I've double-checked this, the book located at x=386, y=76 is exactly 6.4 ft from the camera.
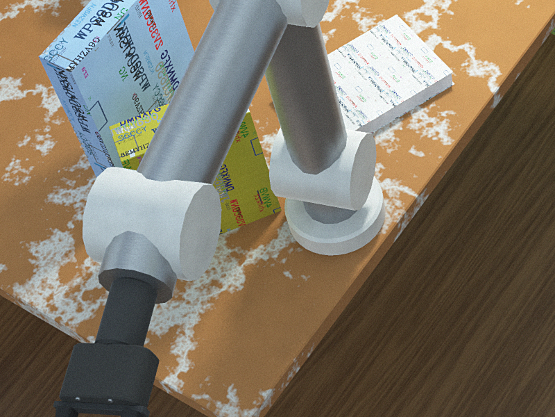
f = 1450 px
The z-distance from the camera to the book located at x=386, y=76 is 6.4 ft.
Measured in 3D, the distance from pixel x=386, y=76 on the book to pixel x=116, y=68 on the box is 1.3 ft.
